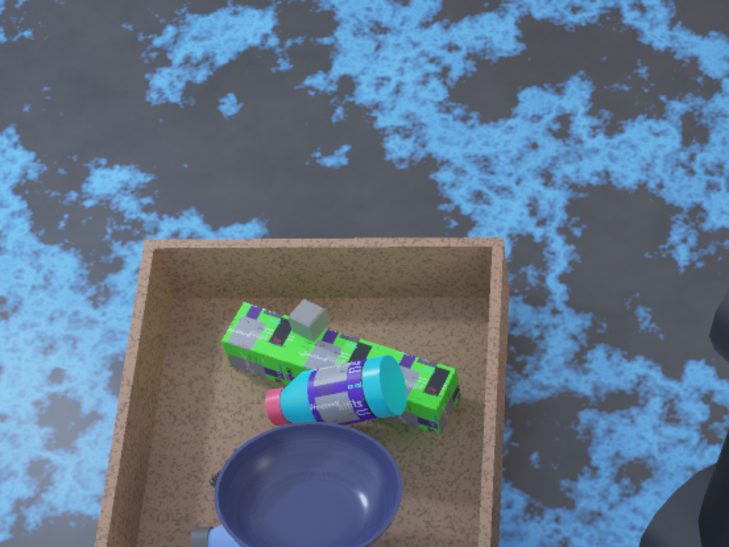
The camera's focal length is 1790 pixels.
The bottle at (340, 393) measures 5 centimeters across.
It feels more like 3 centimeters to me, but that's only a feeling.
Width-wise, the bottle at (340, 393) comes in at 5 centimeters.
